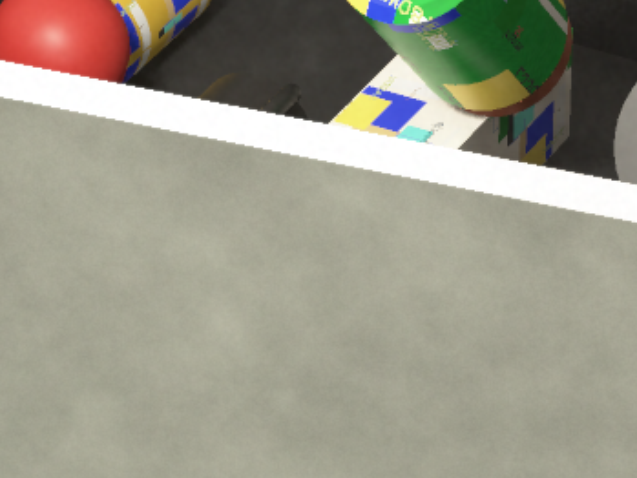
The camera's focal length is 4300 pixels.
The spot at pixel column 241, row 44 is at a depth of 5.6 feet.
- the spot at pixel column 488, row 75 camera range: 5 feet
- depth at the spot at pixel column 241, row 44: 5.6 feet
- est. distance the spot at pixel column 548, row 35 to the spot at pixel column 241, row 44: 0.7 feet
